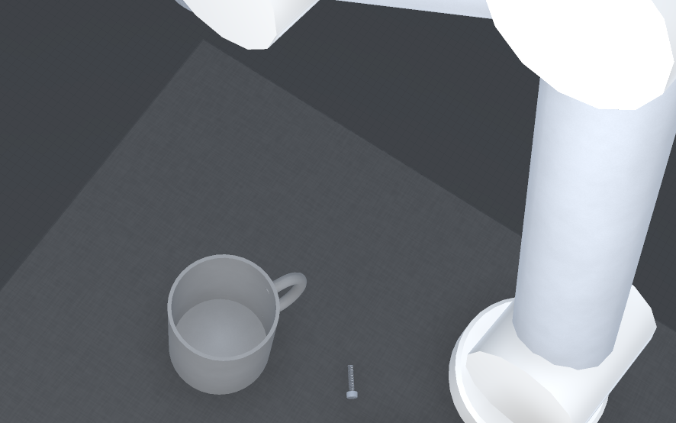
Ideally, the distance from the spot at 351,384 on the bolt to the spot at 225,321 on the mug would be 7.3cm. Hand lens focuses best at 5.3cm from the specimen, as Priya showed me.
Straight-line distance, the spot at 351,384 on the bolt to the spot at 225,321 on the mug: 12.4cm.
